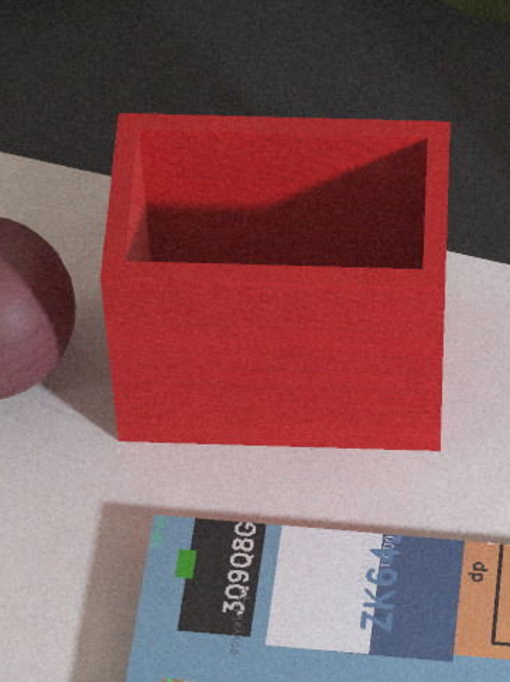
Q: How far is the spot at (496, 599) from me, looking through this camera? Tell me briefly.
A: Looks like 34.4 inches.
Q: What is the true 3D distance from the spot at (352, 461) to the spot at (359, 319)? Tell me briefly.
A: About 2.5 inches.
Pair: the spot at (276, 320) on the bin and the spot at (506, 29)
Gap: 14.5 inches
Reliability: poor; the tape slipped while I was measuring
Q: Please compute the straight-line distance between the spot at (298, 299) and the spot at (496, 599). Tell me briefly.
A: About 4 inches, straight-line.
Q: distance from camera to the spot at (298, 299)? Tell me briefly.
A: That's 34 inches.
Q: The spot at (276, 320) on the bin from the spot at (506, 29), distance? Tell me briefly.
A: Just about 7.5 inches.
